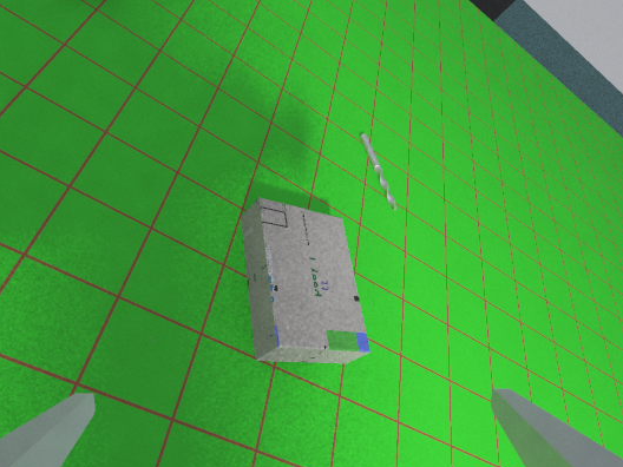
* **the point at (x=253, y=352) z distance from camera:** 25.5 centimeters
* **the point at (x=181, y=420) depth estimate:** 21.7 centimeters
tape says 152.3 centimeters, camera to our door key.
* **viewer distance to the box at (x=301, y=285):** 26.5 centimeters
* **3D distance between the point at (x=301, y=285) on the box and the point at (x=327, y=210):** 9.2 centimeters
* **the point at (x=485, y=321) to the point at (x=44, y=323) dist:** 31.1 centimeters
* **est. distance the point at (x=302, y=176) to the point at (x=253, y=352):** 13.9 centimeters
